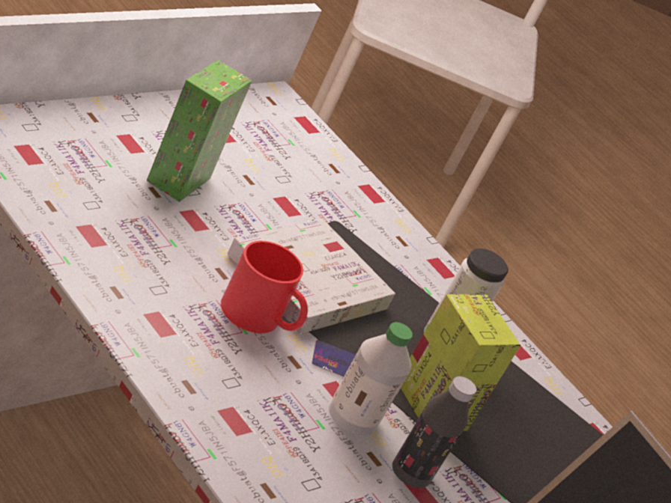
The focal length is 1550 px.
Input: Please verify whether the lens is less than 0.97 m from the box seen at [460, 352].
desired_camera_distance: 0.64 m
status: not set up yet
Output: no
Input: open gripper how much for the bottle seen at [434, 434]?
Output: around 0.05 m
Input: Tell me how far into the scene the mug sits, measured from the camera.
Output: around 2.02 m
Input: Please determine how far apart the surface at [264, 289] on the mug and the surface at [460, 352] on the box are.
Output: around 0.27 m
